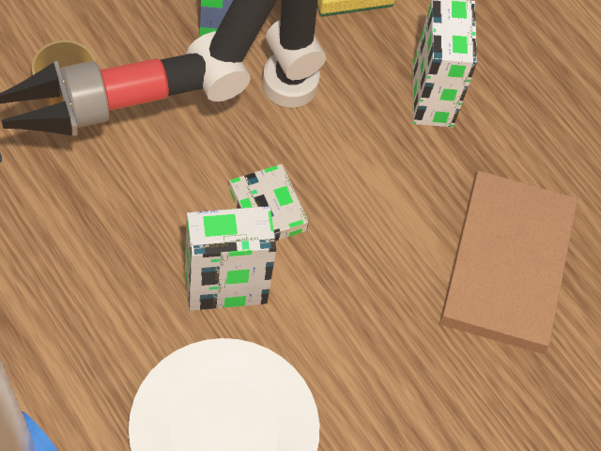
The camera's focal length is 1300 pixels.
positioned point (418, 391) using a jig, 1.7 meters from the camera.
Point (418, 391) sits 1.7 meters from the camera.
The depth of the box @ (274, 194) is 1.78 meters.
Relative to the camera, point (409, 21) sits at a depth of 1.98 meters.
